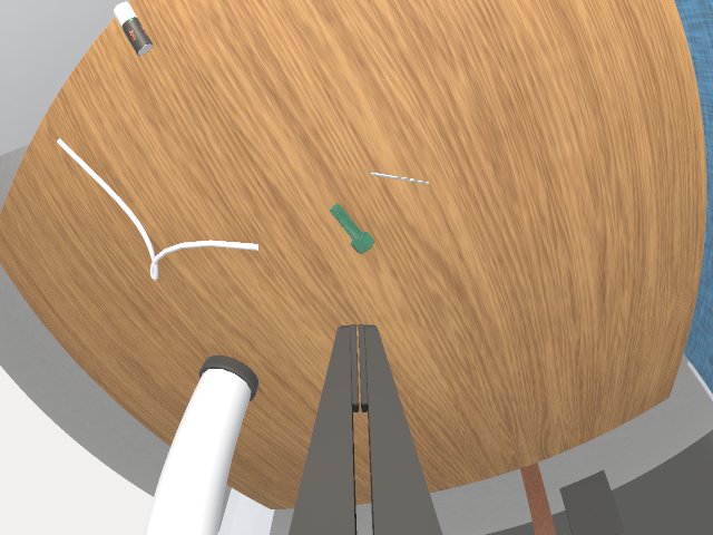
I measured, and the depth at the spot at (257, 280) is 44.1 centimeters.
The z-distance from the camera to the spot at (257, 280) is 44.1 centimeters.
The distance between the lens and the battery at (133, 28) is 25 centimeters.
